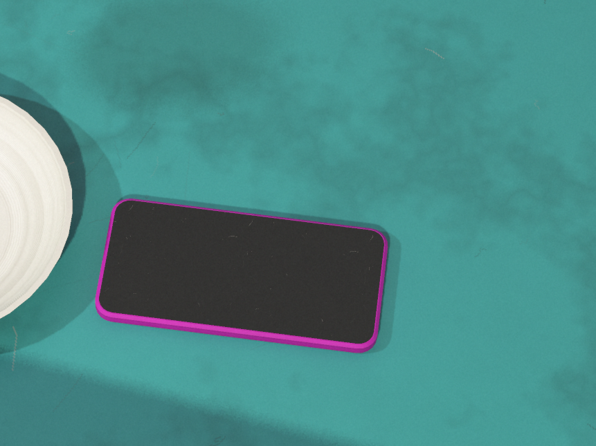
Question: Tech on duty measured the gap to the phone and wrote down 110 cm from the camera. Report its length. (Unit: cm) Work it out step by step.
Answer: Depth ~ 110.0 cm (your figure)
Endpoints: (102, 258), (382, 292)
Span in pixels = sqrt((382 - 102)**2 + (292 - 258)**2) = 282 px
Focal length ~ 2260 px
True span = depth * span in pixels / focal length = 110.0 * 282 / 2260 = 13.7 cm
